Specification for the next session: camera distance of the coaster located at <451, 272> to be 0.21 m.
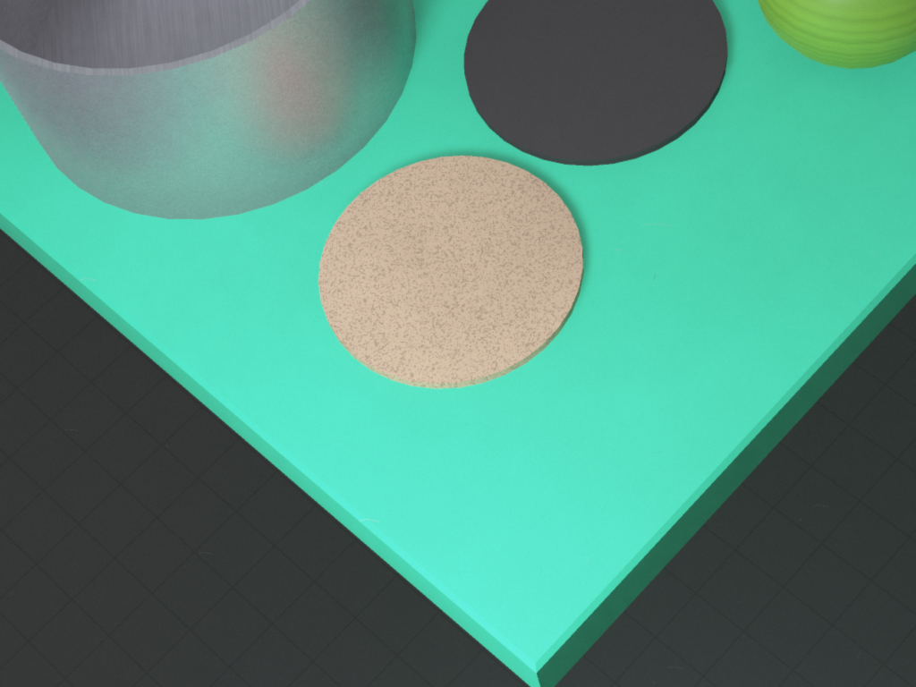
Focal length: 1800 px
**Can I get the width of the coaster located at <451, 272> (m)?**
0.1

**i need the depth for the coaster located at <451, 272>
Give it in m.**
0.673

